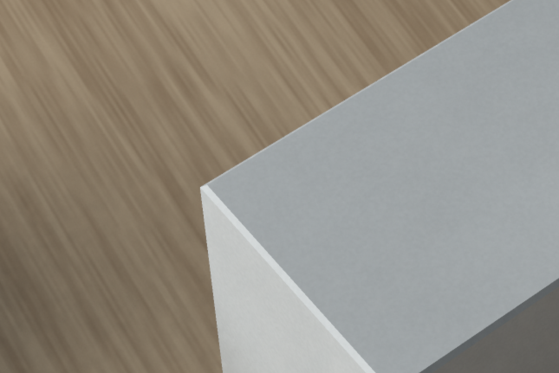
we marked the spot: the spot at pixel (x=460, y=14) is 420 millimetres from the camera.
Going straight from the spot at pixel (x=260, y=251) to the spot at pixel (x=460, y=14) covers 130 millimetres.
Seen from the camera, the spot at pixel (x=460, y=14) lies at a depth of 420 millimetres.
